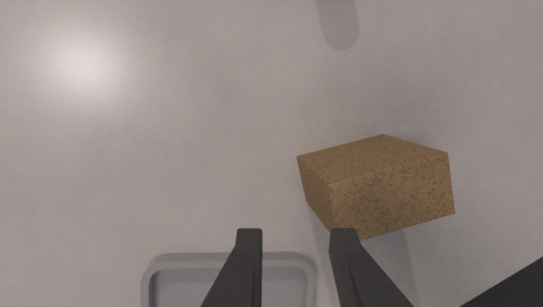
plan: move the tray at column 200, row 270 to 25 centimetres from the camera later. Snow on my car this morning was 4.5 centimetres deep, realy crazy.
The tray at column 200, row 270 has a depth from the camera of 27.7 centimetres.
